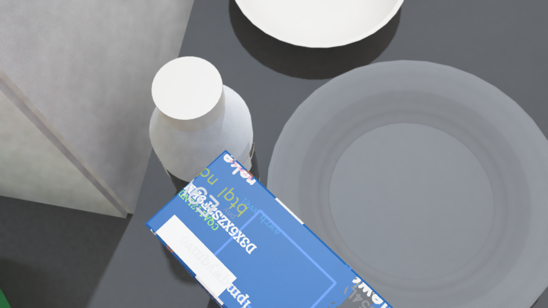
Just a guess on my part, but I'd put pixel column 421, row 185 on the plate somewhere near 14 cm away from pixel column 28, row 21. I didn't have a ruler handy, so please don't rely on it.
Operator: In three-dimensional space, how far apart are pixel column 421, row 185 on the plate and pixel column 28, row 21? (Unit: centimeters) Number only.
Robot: 24.7
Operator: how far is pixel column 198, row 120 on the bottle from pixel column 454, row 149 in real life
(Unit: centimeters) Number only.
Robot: 19.4
